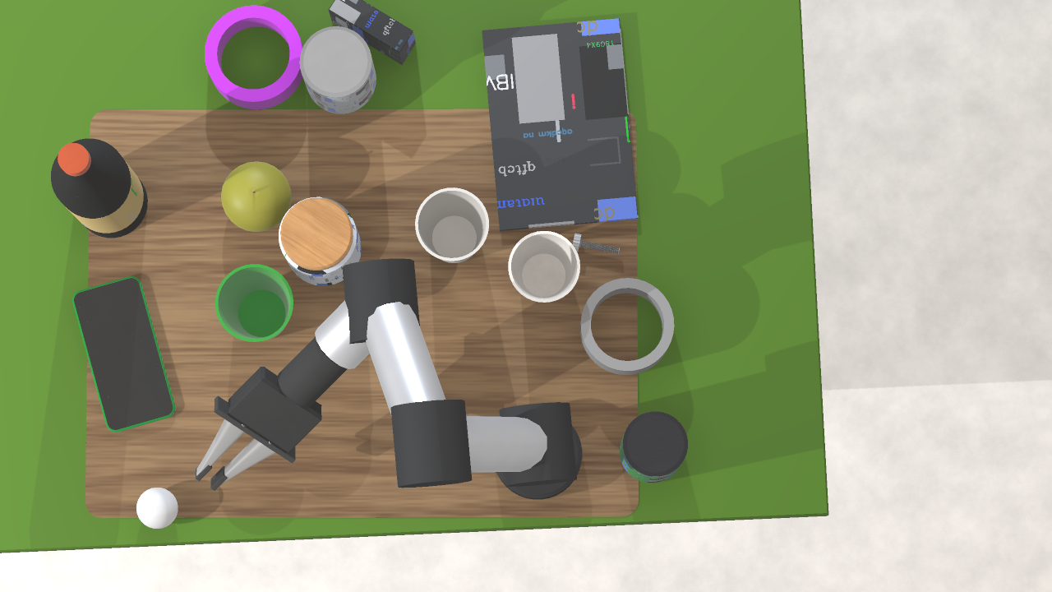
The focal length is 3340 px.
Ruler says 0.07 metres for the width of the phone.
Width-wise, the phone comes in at 0.07 metres.
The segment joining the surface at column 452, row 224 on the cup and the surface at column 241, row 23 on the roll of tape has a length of 0.29 metres.
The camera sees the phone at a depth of 3.32 metres.
